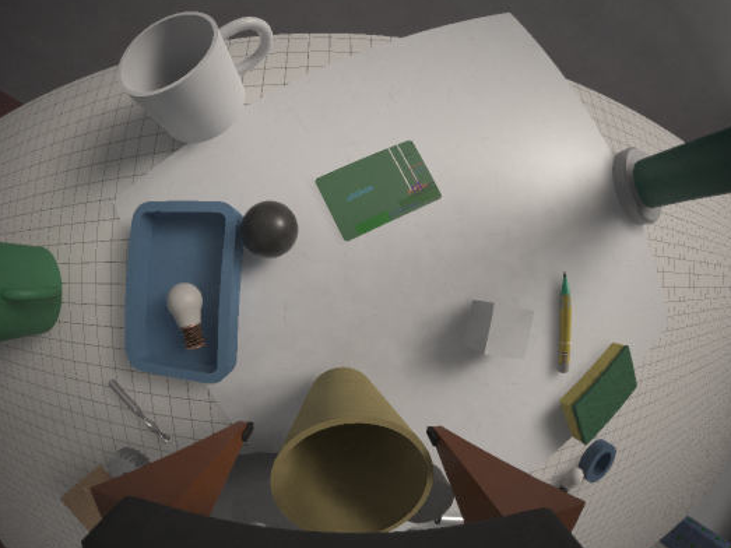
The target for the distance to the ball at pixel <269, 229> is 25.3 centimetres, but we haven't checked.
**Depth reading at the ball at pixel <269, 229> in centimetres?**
18.7 centimetres

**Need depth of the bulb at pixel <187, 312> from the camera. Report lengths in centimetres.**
19.2 centimetres

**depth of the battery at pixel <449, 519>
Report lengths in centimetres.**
22.6 centimetres

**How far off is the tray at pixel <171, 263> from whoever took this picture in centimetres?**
21.2 centimetres

